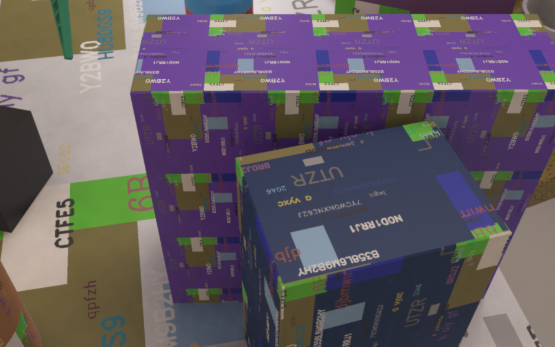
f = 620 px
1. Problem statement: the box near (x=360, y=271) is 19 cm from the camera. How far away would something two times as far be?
38 cm
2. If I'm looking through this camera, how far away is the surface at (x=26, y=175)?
approx. 36.7 cm
